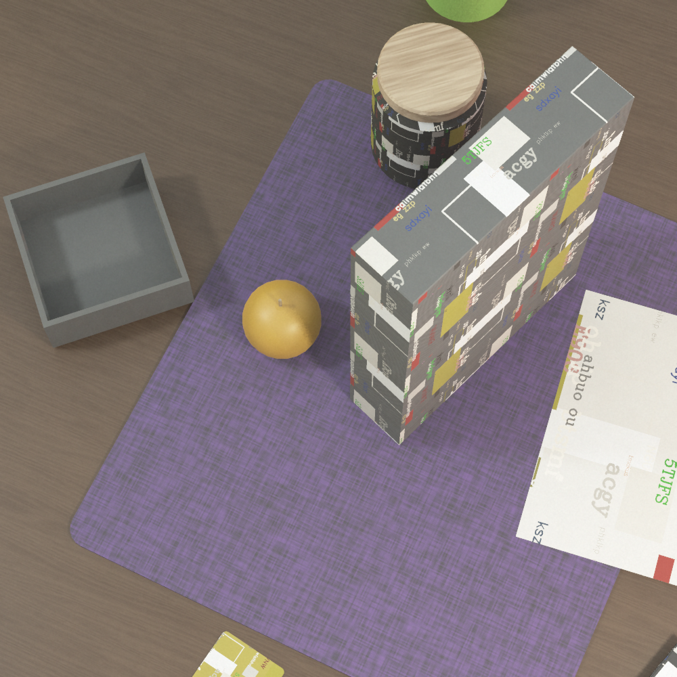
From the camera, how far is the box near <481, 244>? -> It's 97.3 centimetres away.
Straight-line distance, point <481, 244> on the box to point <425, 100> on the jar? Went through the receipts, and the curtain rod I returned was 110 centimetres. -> Around 24.3 centimetres.
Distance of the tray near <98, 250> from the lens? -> 127.3 centimetres or so.
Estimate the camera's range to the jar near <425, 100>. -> 118.4 centimetres or so.
